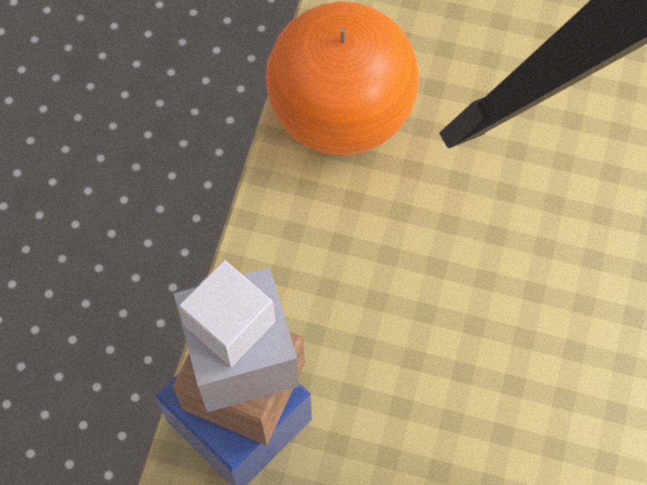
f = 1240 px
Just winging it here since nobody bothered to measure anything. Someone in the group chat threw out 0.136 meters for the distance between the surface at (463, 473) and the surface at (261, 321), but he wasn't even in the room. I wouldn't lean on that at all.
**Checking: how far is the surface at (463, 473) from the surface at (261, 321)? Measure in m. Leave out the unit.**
0.17

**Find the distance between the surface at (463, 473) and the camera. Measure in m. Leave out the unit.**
0.578

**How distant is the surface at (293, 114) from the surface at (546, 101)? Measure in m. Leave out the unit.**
0.144

